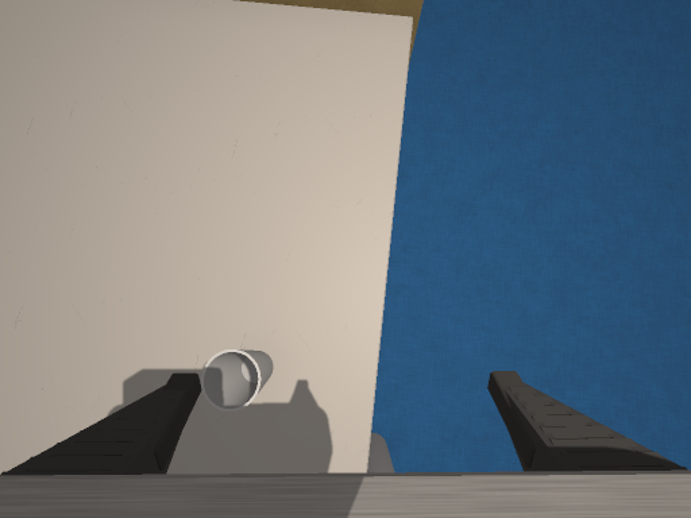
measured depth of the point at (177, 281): 54 centimetres.
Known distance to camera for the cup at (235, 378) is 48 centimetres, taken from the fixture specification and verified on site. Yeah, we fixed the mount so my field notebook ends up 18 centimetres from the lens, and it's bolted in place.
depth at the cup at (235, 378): 48 centimetres.
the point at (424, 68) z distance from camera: 132 centimetres.
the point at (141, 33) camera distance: 60 centimetres.
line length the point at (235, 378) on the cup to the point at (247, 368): 3 centimetres.
